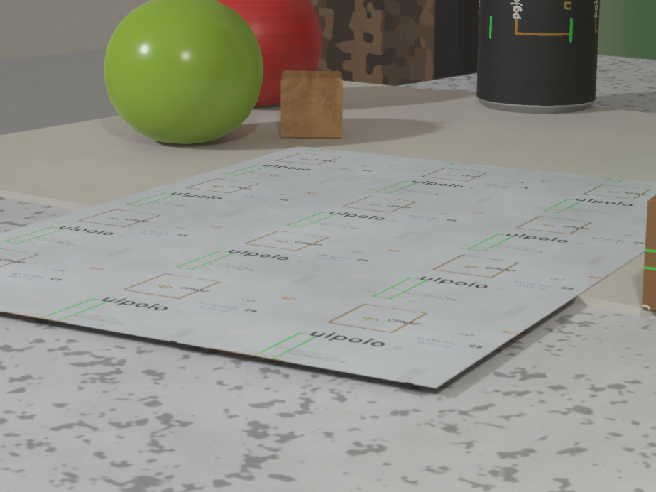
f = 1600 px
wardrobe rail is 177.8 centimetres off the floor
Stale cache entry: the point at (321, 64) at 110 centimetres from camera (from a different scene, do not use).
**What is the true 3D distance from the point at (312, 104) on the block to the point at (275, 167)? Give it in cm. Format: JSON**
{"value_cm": 8.1}

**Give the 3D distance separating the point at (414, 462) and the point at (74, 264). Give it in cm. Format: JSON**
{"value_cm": 20.1}

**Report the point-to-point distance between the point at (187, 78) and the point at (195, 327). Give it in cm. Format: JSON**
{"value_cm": 28.4}

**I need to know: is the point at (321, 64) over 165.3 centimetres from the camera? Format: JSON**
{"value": true}

